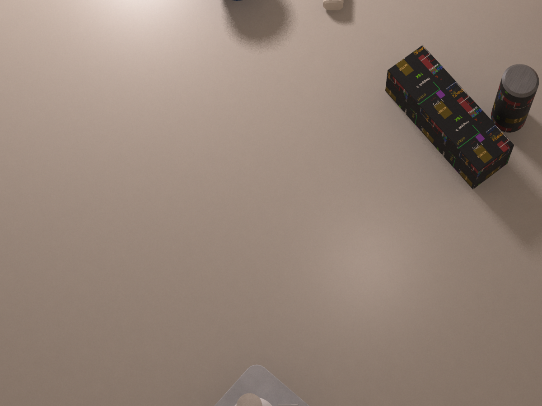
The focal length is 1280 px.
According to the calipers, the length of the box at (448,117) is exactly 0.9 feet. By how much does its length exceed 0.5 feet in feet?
0.4 feet.
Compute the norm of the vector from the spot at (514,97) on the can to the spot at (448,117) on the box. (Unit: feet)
~0.4 feet.
